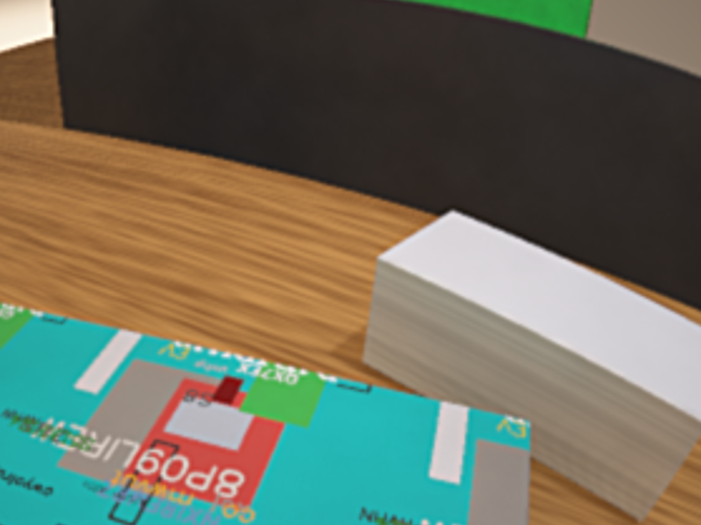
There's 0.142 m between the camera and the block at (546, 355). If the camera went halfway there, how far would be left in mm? 71 mm
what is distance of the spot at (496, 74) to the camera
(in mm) 392 mm
